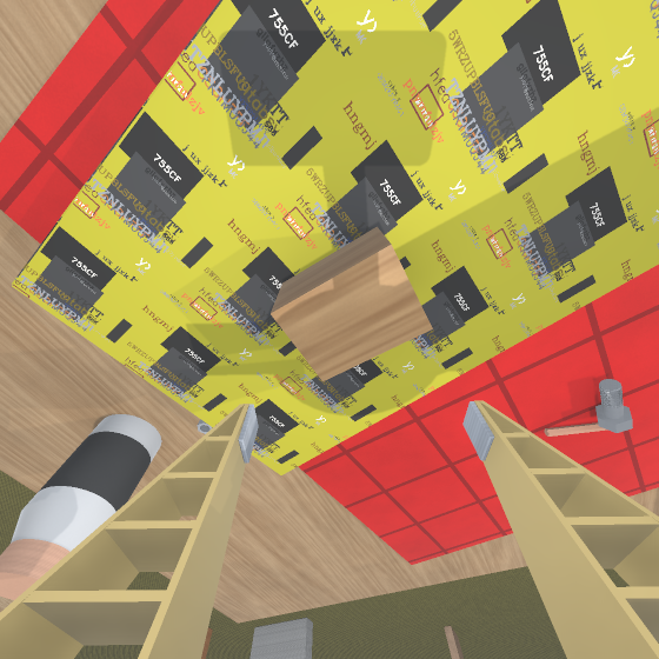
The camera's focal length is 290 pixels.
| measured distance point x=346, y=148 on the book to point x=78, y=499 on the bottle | 8.2 inches |
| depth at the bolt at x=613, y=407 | 7 inches |
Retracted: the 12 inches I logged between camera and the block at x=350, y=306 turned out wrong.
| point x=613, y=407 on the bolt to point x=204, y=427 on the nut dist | 10.2 inches |
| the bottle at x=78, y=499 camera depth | 5.9 inches |
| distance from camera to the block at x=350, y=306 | 4 inches |
